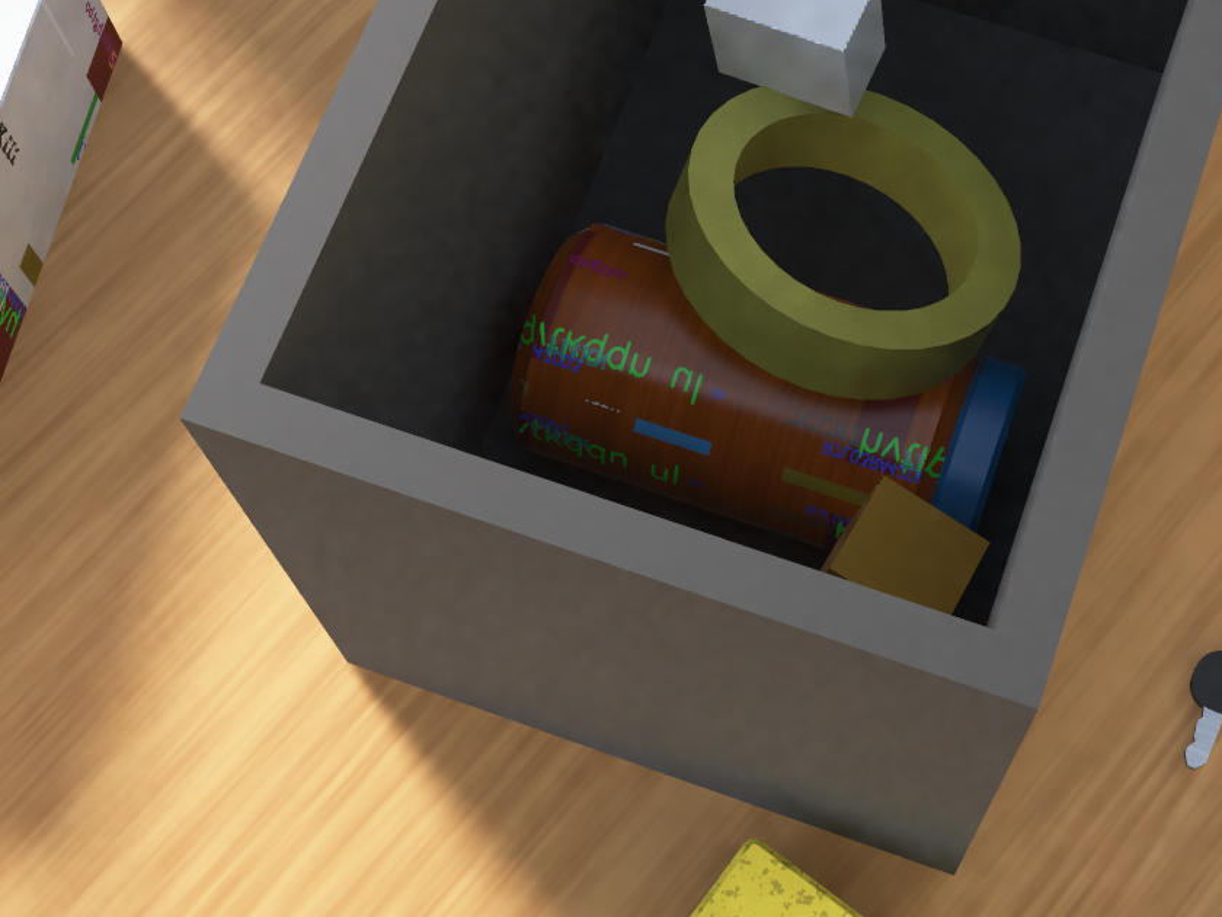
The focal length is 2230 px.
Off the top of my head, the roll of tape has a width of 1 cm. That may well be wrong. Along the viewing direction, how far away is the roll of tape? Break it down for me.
Actual size ≈ 10.0 cm
Endpoints: (685, 163), (995, 318)
Size in the image = √((995 − 685)² + (318 − 163)²) = 347 px
Distance from the camera = focal length × actual size / size in the image = 2230 × 10.0 / 347 = 64.3 cm
